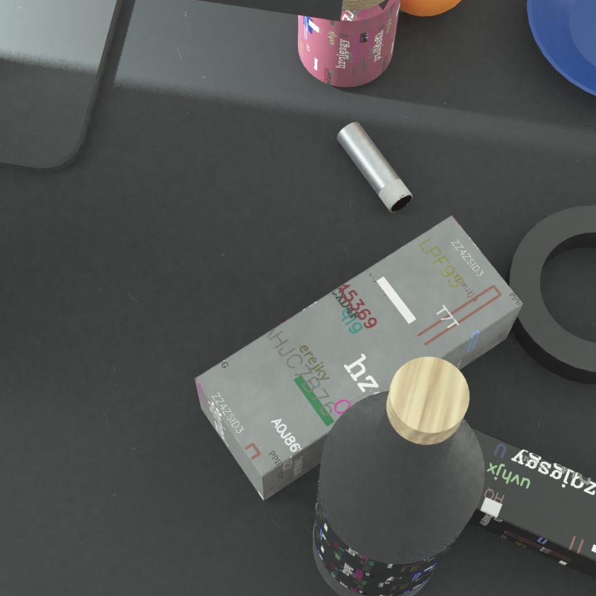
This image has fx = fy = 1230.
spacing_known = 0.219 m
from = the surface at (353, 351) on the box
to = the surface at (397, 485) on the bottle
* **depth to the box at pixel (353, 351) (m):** 0.776
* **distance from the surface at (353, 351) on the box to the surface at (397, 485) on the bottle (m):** 0.219
